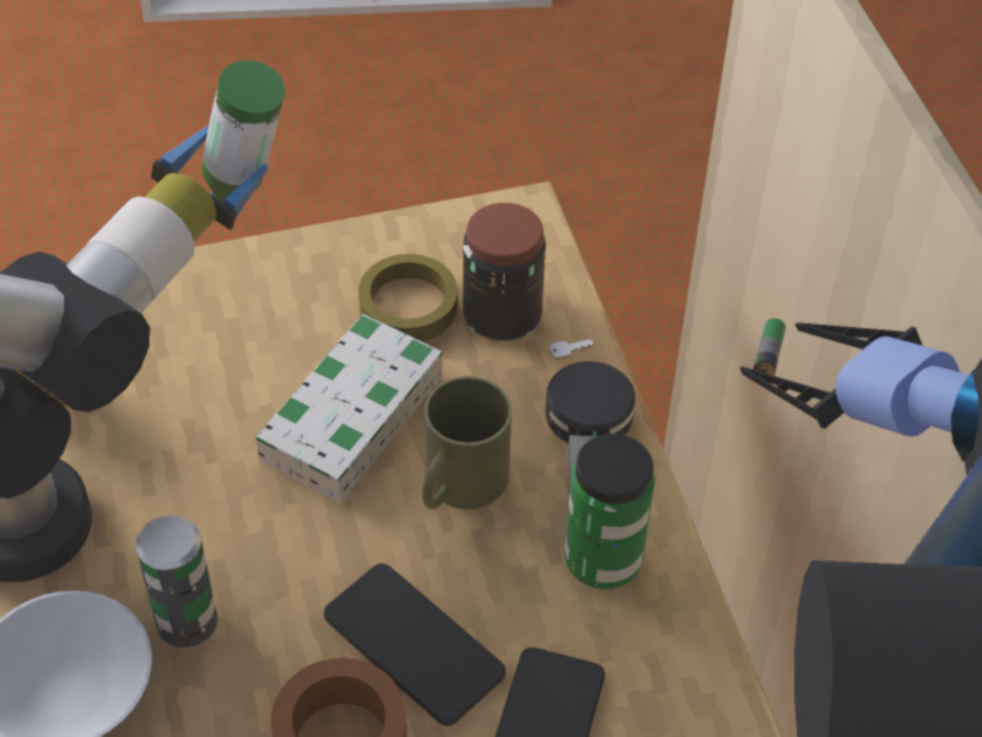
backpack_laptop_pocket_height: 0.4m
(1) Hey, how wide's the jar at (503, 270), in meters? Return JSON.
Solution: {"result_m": 0.08}
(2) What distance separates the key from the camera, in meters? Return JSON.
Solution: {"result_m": 1.7}
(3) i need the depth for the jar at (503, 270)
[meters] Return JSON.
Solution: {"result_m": 1.63}
